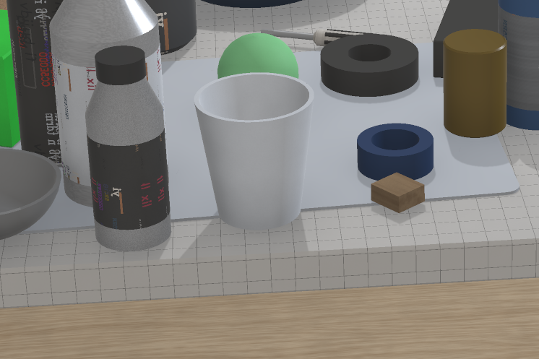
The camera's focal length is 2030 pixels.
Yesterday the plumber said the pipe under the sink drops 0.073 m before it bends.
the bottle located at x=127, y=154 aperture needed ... 0.05 m
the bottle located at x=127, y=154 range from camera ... 1.22 m
